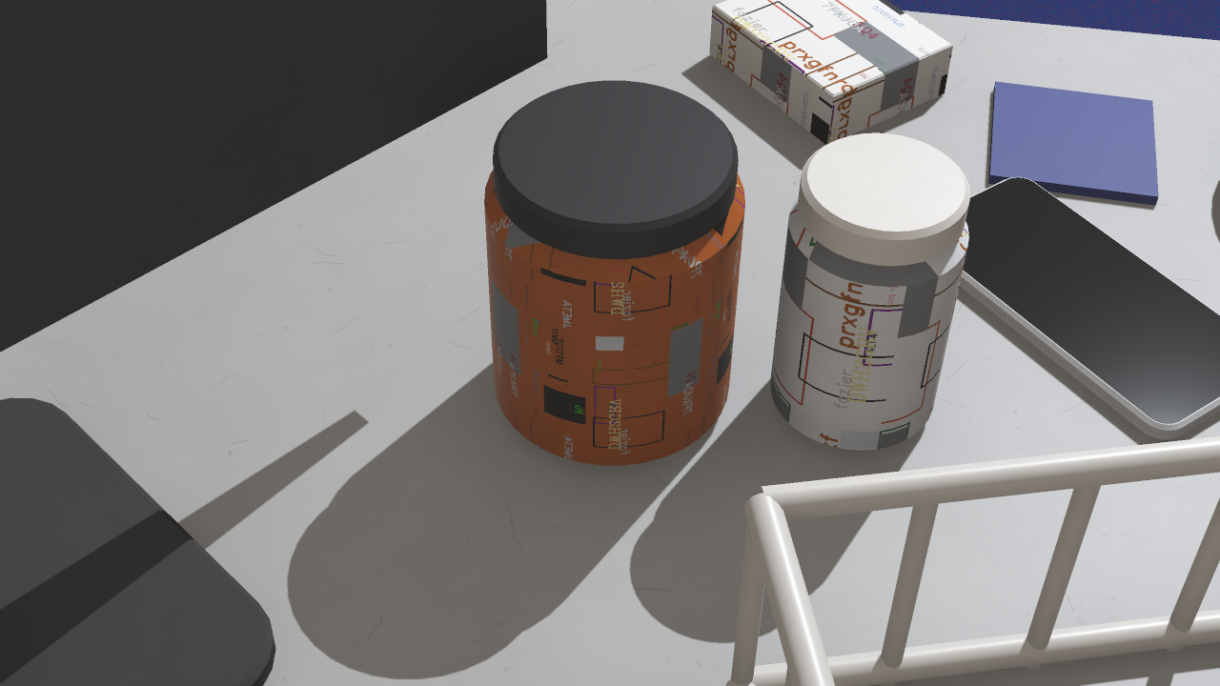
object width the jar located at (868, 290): 6 cm
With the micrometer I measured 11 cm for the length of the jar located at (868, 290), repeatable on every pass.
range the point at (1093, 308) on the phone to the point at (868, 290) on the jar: 14 cm
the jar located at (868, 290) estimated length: 11 cm
